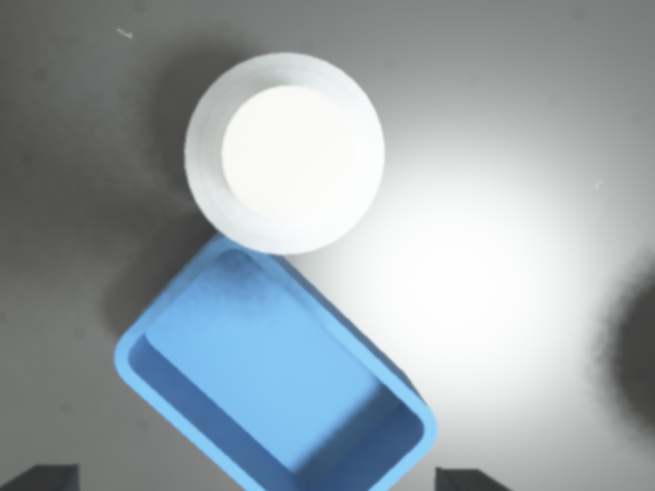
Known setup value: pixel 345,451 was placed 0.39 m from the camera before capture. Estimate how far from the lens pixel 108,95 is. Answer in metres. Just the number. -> 0.358
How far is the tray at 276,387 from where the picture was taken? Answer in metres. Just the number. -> 0.382
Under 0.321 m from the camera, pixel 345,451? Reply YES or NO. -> NO.
